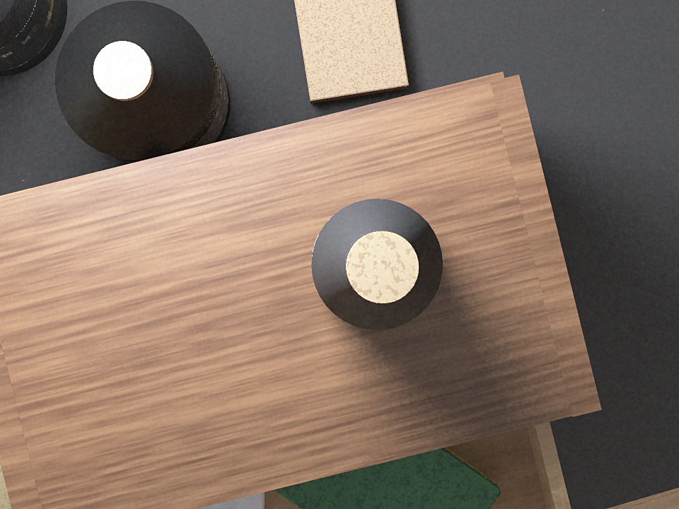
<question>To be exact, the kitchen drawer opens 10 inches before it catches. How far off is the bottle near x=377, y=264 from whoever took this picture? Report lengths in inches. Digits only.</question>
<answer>38</answer>
